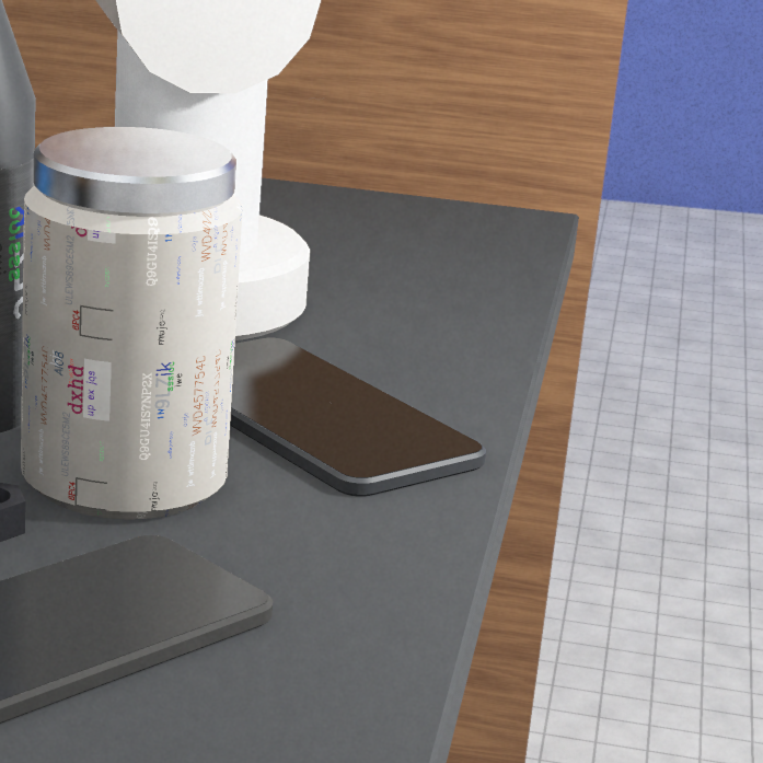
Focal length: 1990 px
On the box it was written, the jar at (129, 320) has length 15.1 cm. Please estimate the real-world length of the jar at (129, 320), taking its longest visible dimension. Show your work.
Real size ≈ 15.1 cm (from the question)
There's nothing to calculate: the length is 15.1 cm.
